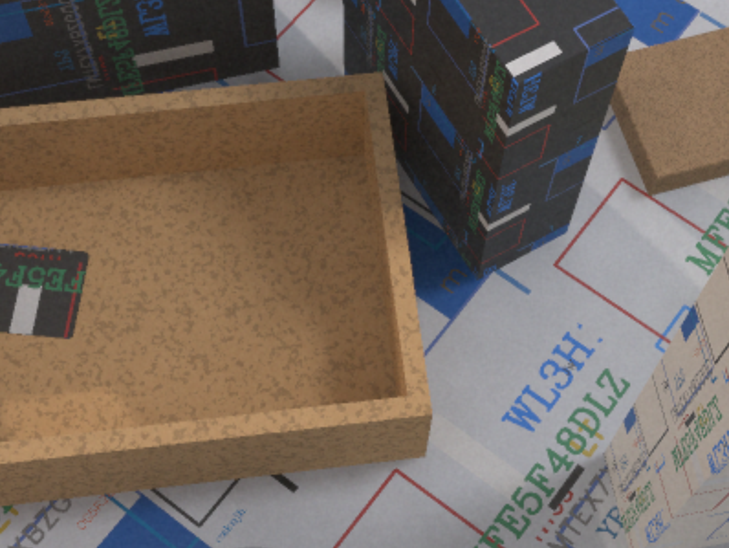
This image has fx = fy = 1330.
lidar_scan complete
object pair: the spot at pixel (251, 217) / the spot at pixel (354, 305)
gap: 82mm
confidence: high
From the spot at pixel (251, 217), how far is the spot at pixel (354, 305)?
82mm
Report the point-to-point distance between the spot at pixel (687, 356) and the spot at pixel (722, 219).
257mm
